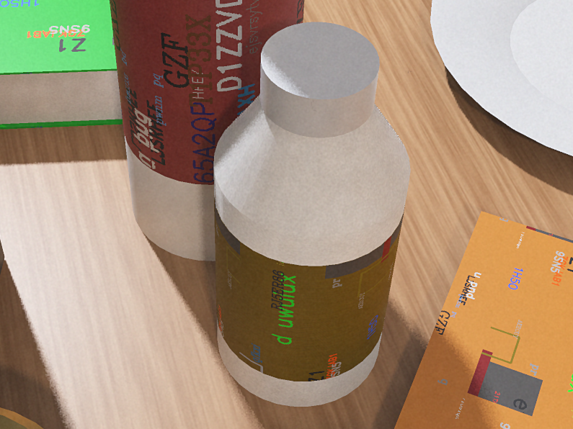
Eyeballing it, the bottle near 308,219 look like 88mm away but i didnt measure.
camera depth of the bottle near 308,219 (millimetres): 273
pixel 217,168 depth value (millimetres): 288
